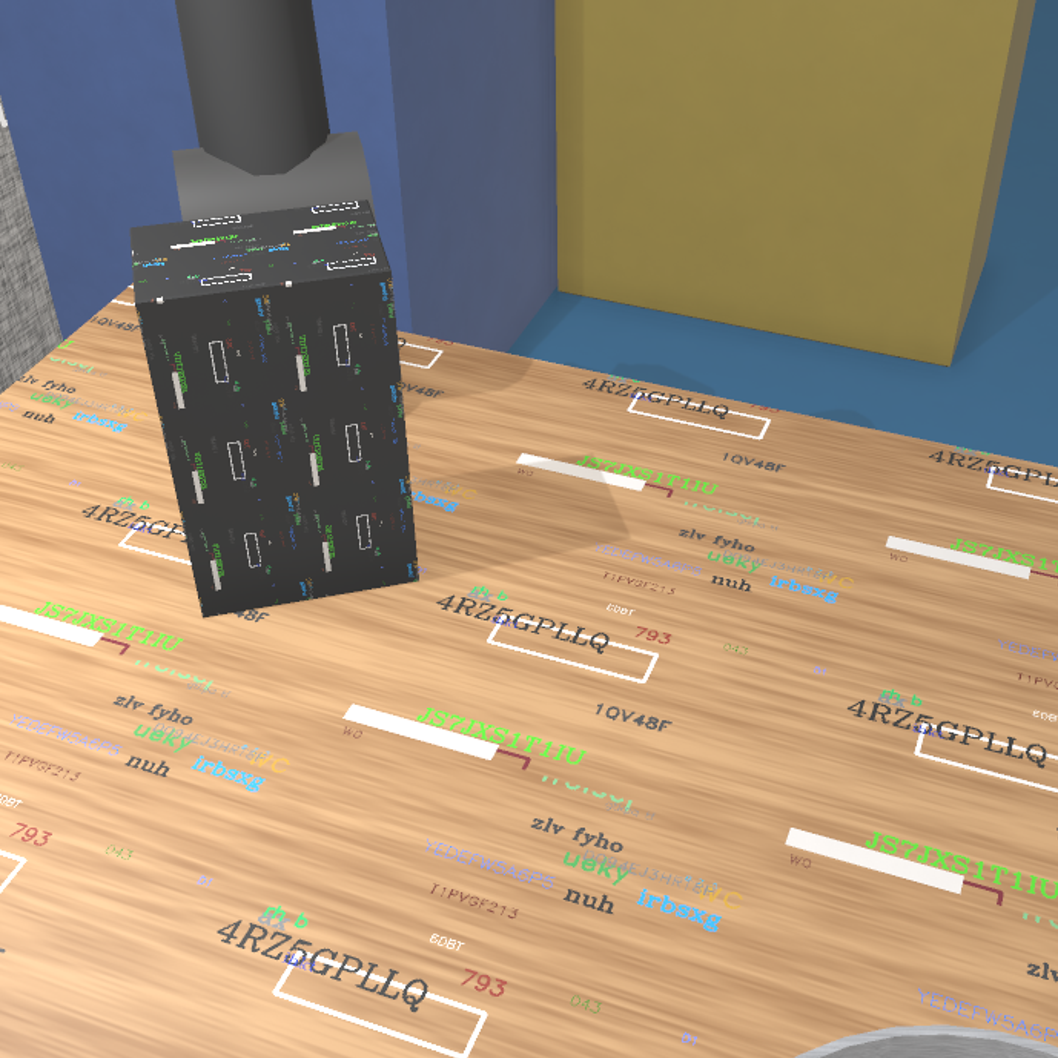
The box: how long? 179 mm
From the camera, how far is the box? 636 mm
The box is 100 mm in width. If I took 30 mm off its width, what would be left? 70 mm
